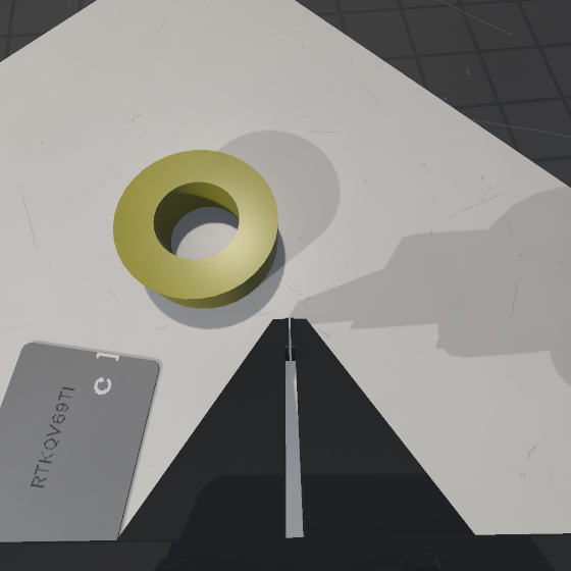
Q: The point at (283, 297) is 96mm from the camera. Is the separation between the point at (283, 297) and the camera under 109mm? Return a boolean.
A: true
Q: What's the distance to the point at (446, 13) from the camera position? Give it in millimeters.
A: roughly 131mm
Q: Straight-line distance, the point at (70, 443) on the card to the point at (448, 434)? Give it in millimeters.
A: roughly 108mm
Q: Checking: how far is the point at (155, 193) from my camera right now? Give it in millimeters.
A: roughly 88mm
